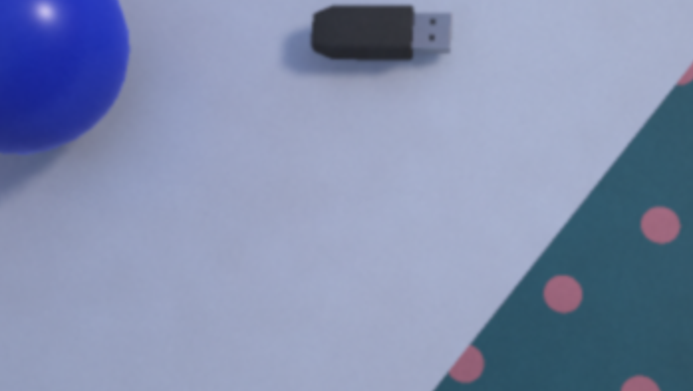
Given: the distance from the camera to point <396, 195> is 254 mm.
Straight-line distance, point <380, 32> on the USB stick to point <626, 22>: 75 mm.
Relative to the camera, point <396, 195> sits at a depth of 254 mm.
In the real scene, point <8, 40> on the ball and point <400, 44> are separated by 109 mm, point to point.
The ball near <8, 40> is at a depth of 220 mm.
